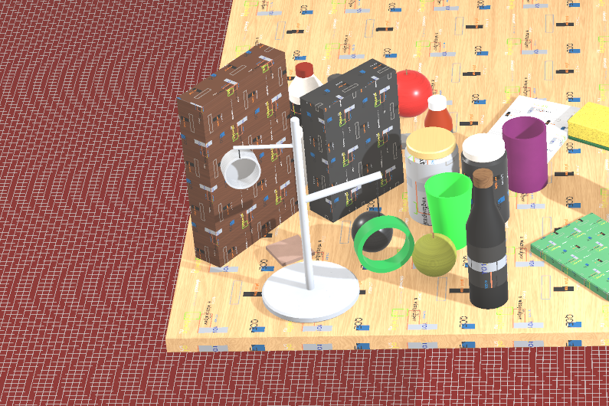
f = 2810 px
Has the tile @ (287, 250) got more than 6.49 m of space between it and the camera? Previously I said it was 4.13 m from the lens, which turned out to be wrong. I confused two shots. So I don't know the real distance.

No.

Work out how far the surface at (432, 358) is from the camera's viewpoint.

About 5.62 m.

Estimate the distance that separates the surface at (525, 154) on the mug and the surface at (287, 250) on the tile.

About 0.42 m.

